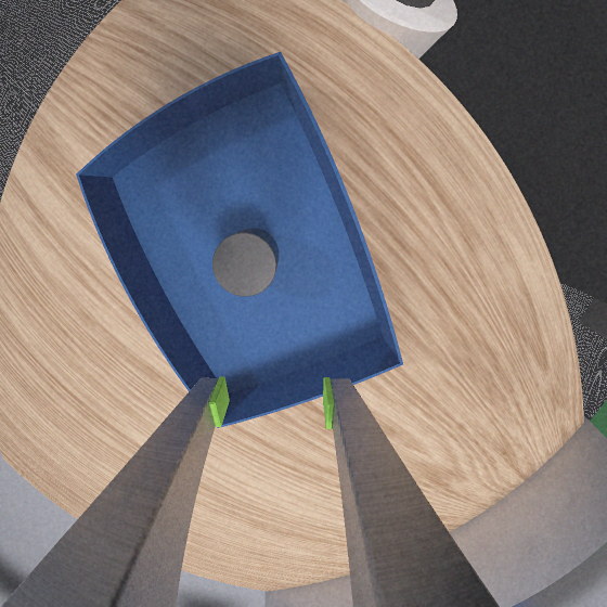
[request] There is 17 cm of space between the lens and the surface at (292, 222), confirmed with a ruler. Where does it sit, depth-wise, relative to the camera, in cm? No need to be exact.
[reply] 17 cm
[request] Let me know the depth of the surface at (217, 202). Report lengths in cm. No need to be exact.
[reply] 16 cm
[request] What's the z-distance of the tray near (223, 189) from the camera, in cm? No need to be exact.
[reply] 16 cm
